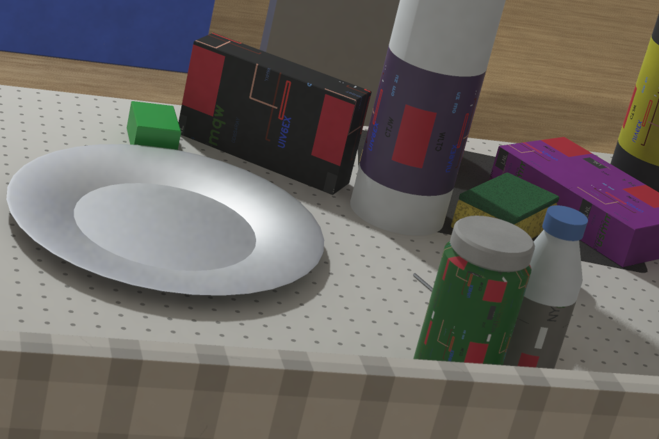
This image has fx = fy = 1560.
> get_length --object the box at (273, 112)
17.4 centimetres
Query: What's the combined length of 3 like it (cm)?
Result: 52.2 centimetres.
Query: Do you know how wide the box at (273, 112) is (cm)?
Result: 10.1 centimetres.
